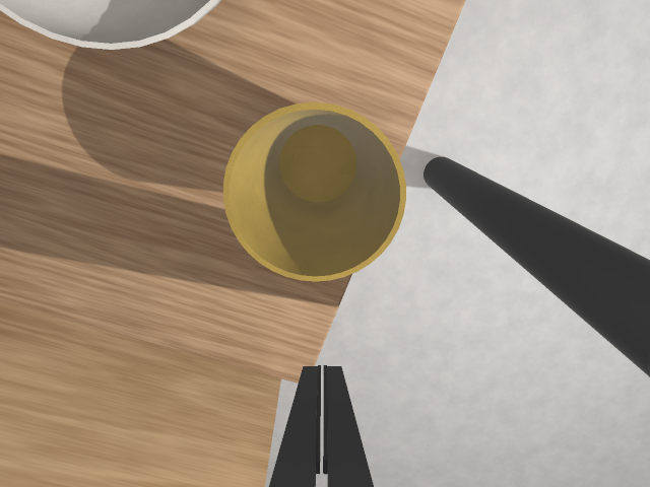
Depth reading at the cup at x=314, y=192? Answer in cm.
28.9
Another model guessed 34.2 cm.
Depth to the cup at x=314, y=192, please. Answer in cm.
28.9
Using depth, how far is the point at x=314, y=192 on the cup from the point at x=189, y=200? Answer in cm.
9.6
